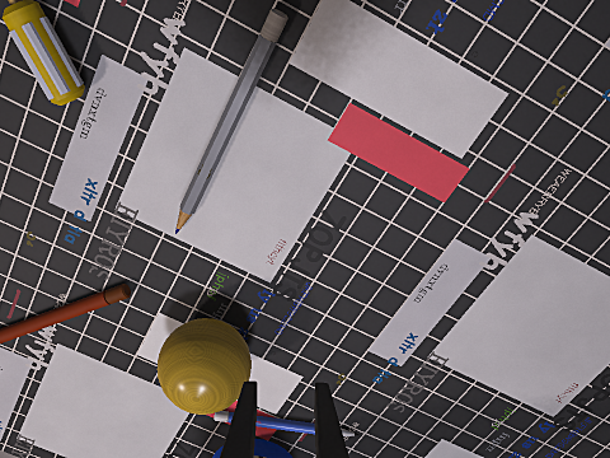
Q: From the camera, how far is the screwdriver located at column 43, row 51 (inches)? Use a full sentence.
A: In camera coordinates, the screwdriver located at column 43, row 51 has a depth of 10.5 inches.
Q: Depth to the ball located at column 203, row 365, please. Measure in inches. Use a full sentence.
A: The camera sees the ball located at column 203, row 365 at a depth of 12.4 inches.
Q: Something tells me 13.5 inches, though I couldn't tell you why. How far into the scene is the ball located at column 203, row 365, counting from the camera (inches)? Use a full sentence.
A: In camera coordinates, the ball located at column 203, row 365 has a depth of 12.4 inches.
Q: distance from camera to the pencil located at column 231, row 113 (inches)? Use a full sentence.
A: The depth of the pencil located at column 231, row 113 is 11.4 inches.
